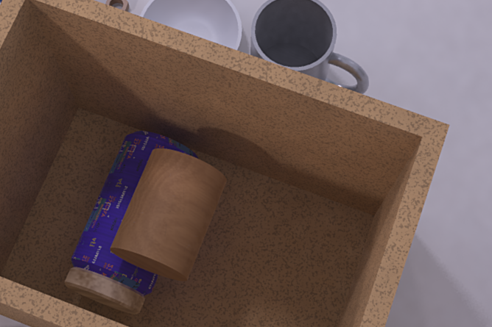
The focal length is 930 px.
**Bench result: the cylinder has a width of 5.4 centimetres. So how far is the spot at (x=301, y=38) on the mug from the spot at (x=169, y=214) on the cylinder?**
21.6 centimetres

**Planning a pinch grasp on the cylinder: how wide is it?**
5.4 centimetres

